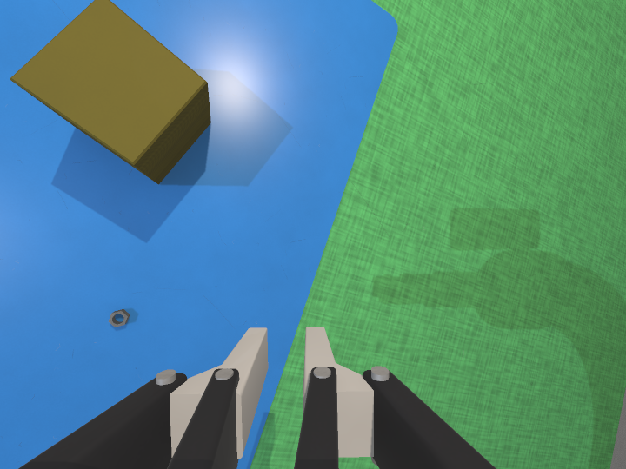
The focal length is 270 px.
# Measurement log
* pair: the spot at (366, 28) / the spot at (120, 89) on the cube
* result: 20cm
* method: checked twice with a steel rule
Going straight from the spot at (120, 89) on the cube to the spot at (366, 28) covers 20cm.
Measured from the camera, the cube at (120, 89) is 12.5cm away.
